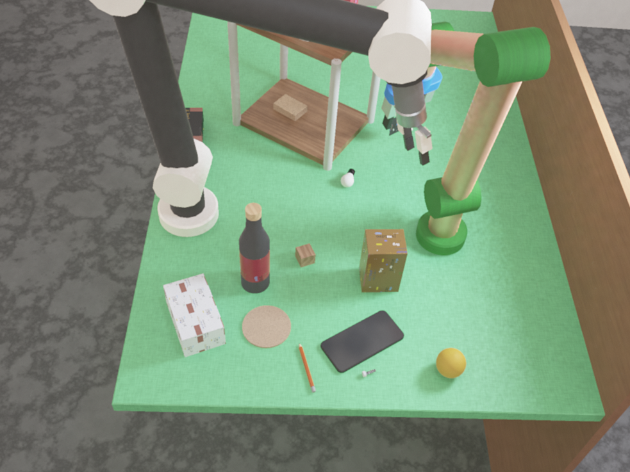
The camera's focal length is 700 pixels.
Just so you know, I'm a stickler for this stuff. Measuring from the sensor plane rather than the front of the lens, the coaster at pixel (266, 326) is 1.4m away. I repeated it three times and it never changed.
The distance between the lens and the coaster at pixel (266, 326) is 1.4m.
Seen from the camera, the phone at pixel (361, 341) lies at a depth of 1.39m.
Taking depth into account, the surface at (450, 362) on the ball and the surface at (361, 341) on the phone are 0.18m apart.
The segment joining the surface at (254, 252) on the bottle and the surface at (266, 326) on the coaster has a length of 0.16m.
